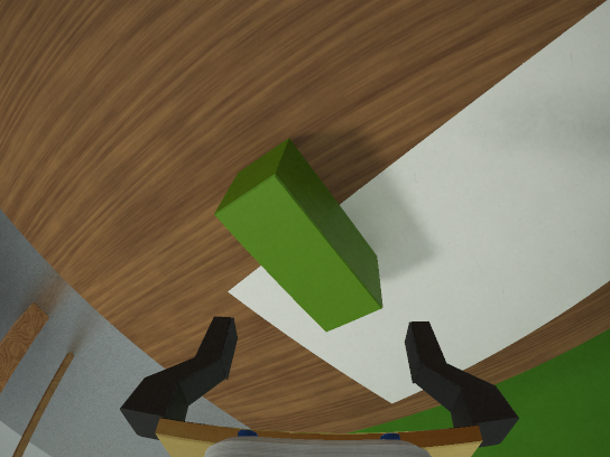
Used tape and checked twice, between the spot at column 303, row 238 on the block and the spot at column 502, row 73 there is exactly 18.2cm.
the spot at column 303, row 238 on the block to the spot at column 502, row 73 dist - 18.2cm
